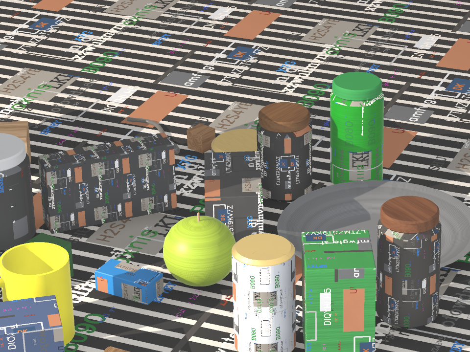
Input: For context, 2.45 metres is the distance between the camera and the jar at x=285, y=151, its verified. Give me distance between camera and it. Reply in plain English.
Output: 2.45 metres from the camera.
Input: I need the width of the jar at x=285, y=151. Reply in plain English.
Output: 0.08 metres wide.
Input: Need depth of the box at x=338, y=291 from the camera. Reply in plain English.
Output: It's 2.04 metres away.
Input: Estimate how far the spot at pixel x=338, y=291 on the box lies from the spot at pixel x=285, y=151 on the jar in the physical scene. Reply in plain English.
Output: Straight line: 0.45 metres.
